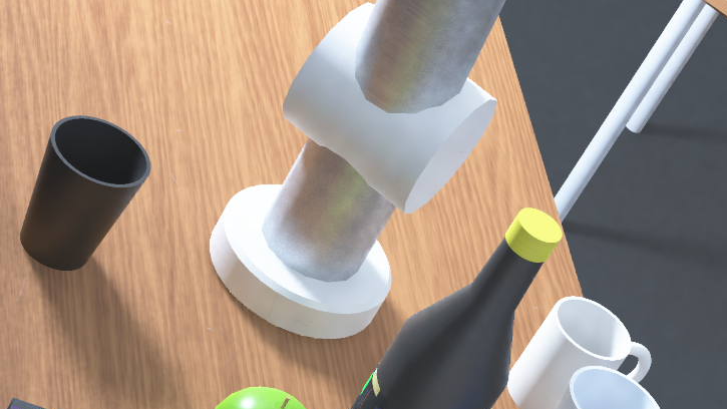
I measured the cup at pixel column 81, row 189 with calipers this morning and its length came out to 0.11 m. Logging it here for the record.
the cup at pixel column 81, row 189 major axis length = 0.11 m
